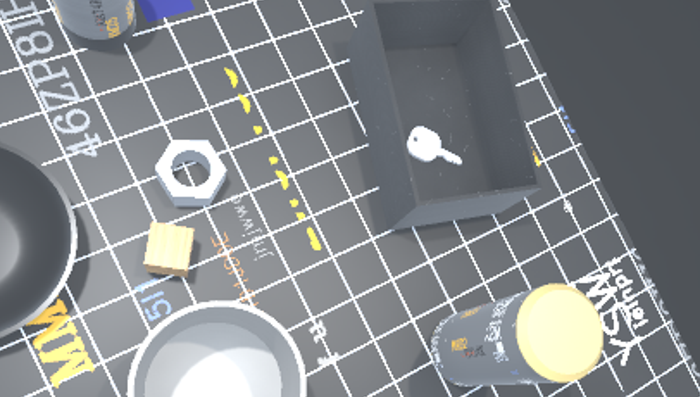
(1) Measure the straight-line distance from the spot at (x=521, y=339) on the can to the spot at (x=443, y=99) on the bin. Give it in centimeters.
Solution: 23.6cm
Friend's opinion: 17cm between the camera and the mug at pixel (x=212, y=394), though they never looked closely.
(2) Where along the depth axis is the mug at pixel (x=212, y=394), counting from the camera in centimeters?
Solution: 39.3cm
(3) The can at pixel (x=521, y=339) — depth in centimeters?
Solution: 31.7cm
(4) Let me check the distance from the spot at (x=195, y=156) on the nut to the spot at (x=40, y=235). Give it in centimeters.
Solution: 10.7cm
